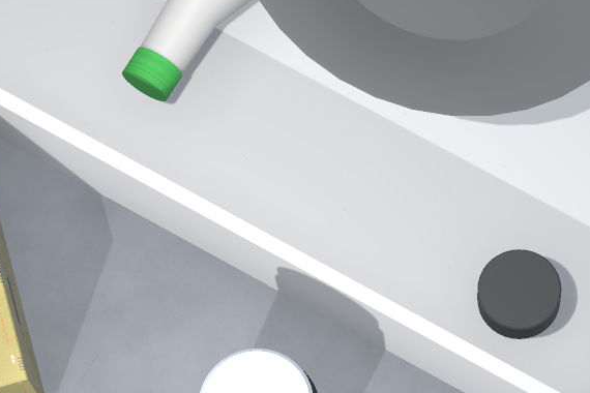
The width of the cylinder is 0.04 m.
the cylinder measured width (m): 0.04
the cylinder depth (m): 1.24
